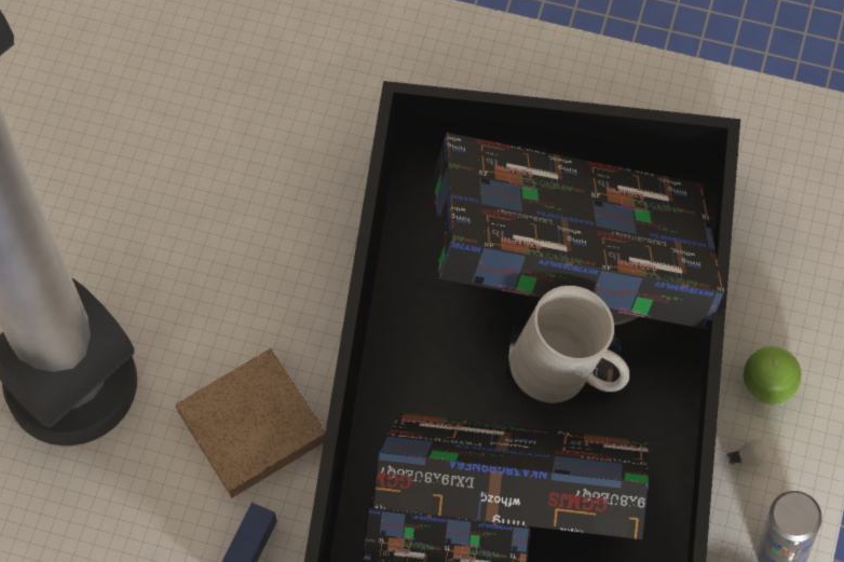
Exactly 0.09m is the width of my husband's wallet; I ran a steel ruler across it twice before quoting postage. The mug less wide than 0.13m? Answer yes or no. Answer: yes
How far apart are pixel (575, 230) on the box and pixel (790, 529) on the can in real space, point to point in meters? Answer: approximately 0.38m
